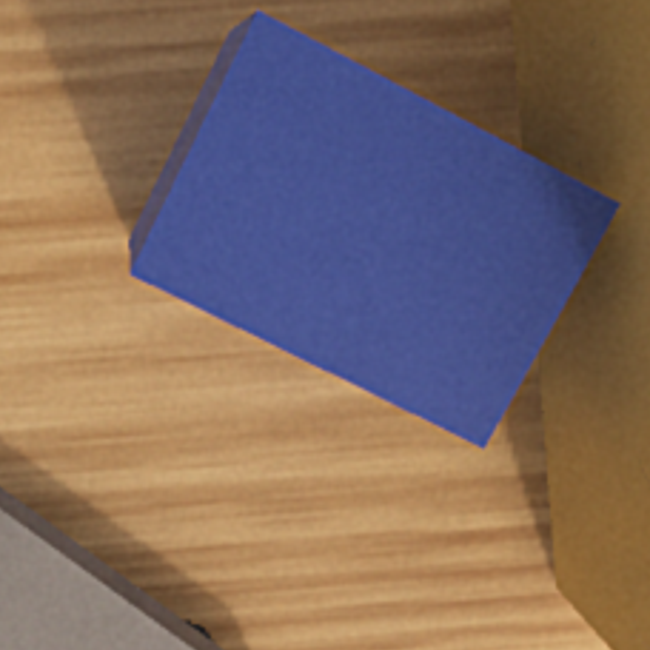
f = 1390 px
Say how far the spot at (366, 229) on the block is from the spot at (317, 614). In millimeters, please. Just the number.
67

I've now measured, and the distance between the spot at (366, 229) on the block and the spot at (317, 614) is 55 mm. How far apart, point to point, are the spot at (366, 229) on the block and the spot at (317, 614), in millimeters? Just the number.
55

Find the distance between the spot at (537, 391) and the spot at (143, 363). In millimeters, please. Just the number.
43

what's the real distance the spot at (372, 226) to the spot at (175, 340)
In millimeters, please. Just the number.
38

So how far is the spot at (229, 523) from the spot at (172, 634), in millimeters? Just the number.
14

